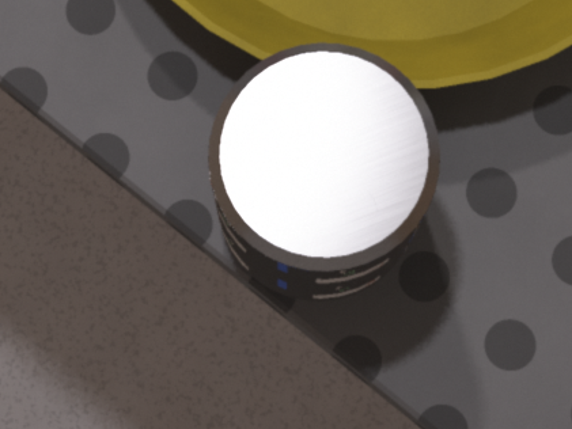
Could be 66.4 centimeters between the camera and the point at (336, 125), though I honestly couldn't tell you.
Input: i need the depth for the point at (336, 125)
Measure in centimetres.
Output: 61.7
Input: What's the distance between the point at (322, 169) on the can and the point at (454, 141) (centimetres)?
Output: 12.5
